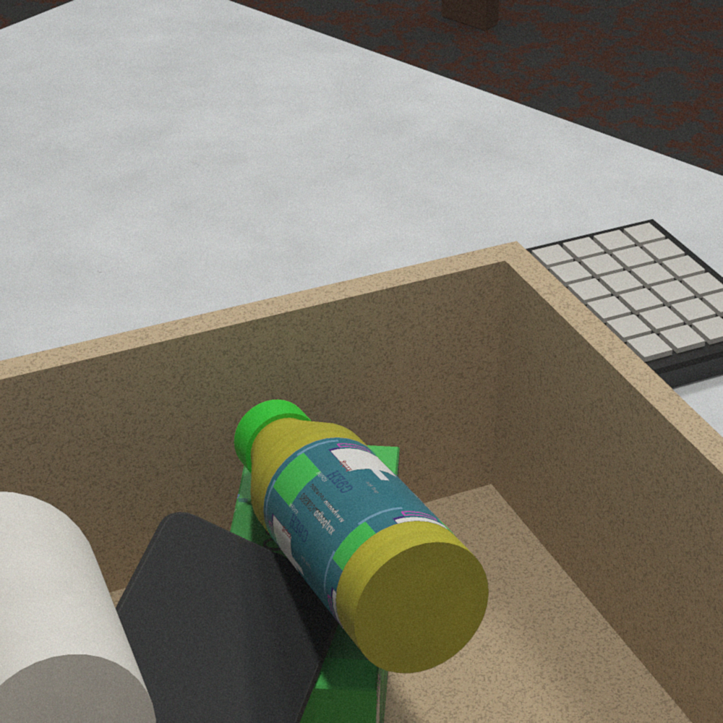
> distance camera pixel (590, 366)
70.2 cm
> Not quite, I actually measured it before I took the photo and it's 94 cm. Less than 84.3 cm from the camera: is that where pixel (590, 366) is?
no
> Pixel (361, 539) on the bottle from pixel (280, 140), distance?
75.3 cm
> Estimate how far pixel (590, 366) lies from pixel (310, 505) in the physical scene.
20.5 cm
